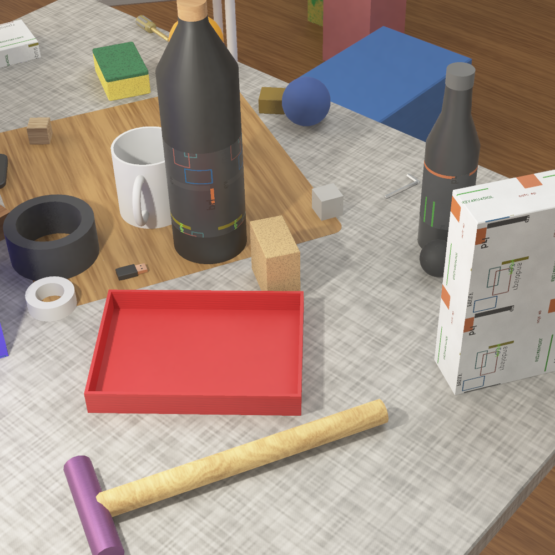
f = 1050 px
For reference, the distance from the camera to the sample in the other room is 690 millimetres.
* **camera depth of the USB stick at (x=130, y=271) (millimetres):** 1214
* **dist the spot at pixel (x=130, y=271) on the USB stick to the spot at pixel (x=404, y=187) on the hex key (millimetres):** 367
